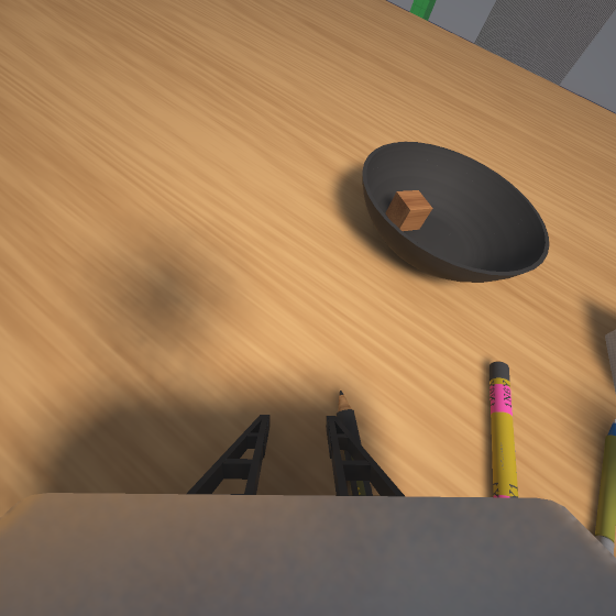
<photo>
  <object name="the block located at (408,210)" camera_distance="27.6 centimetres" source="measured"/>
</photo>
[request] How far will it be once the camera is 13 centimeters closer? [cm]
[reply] 14.6 centimeters.
